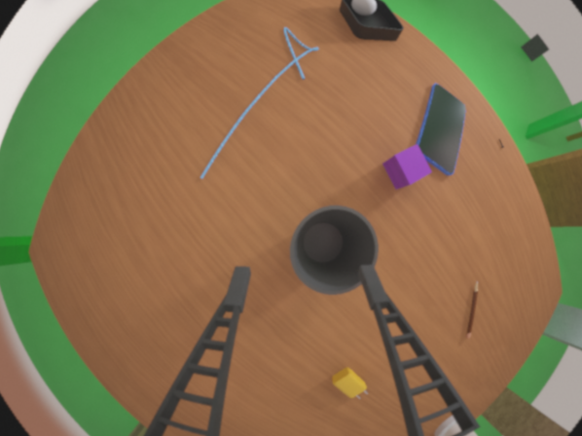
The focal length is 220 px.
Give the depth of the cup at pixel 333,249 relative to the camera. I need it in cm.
23.7
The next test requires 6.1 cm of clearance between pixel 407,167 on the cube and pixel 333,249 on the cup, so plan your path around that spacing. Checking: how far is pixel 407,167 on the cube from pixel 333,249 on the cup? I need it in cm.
12.3
